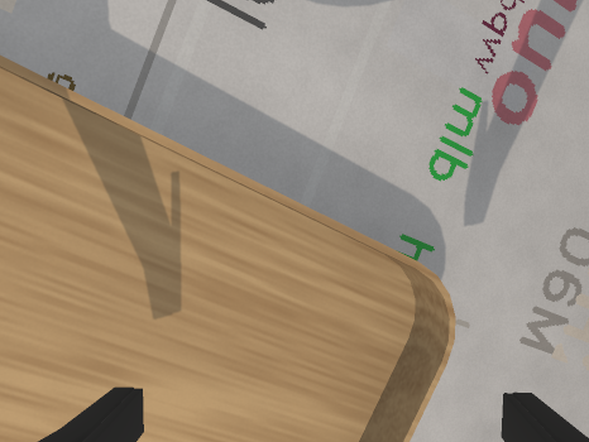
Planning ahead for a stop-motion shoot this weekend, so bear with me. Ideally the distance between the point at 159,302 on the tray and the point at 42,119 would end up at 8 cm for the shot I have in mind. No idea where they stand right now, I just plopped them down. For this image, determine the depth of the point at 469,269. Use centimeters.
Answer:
17.1 centimetres.
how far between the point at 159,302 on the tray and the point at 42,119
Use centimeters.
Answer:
5.6 centimetres.
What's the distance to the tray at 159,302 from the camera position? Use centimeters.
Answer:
14.2 centimetres.
